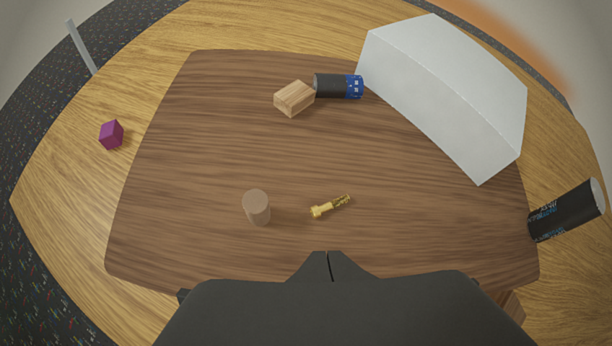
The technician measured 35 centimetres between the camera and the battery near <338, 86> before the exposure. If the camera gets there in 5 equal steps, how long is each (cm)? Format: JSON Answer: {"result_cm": 7}
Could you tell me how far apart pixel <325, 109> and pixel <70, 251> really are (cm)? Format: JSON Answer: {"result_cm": 47.2}
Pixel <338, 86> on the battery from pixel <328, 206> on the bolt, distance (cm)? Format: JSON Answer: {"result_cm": 19.2}
